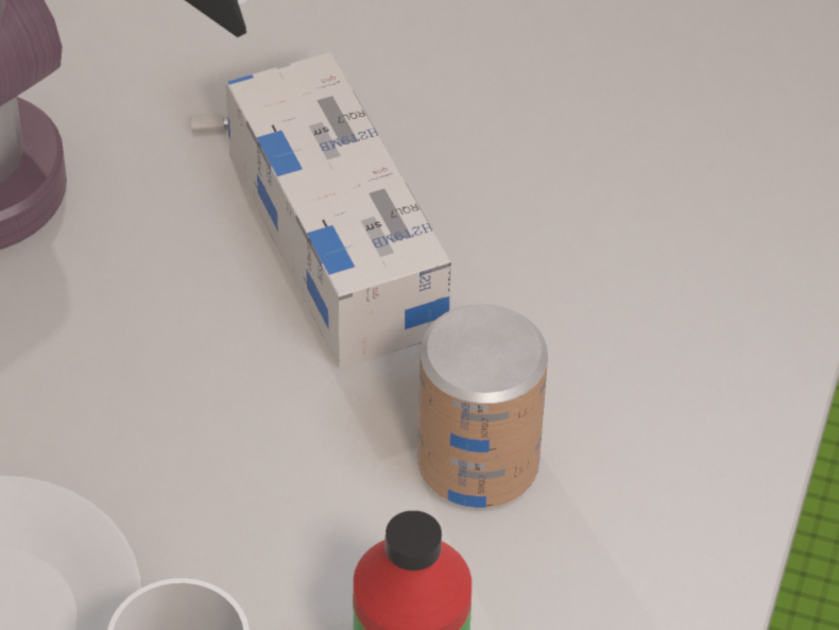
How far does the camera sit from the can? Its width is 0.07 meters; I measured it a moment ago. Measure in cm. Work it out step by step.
Actual span = 7.0 cm (from the question)
Opposite edges: (418, 404), (542, 407)
Span in the image = √((542 − 418)² + (407 − 404)²) = 124 px
Focal length ≈ 2650 px
Distance = focal length × actual span / span in the image = 2650 × 7.0 / 124 = 149.6 cm
